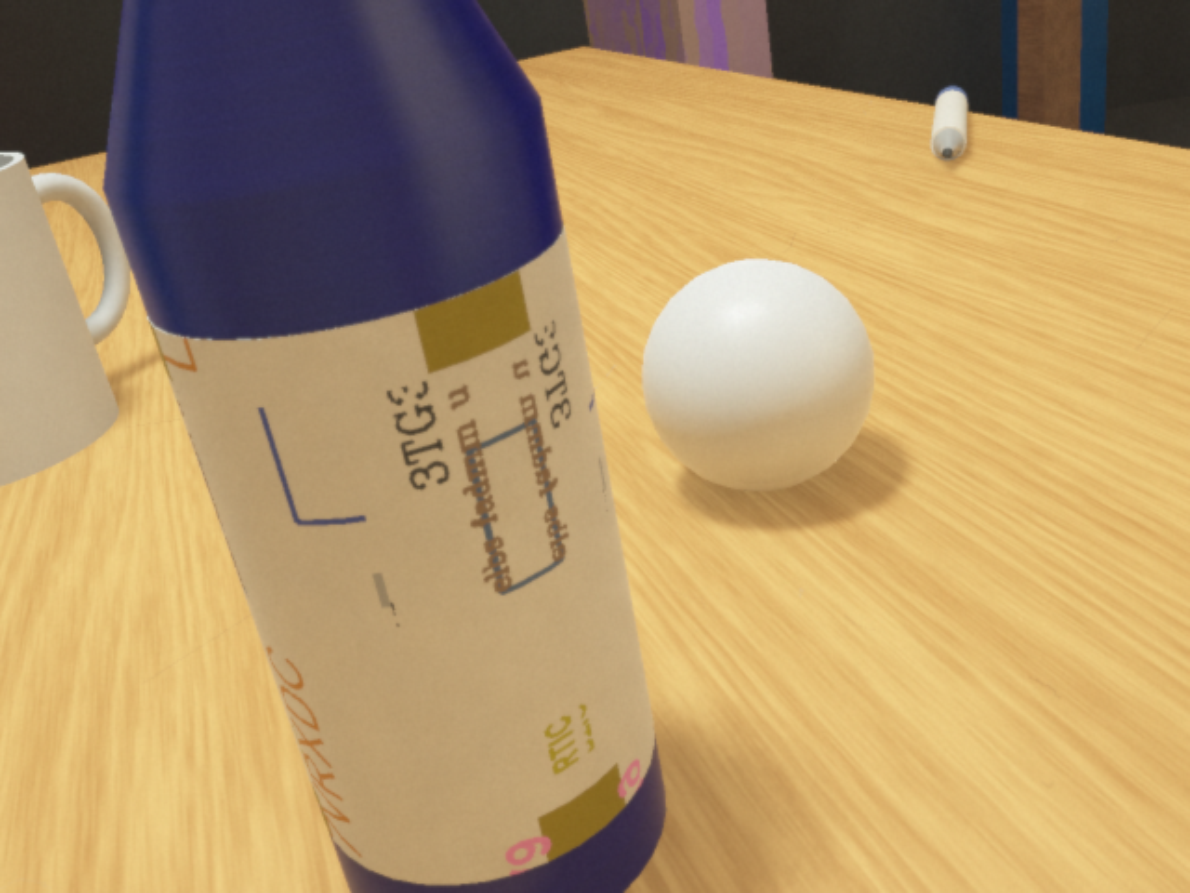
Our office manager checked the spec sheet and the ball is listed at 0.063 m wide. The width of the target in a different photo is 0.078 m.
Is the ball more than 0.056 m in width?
Yes.
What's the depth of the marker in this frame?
0.629 m.
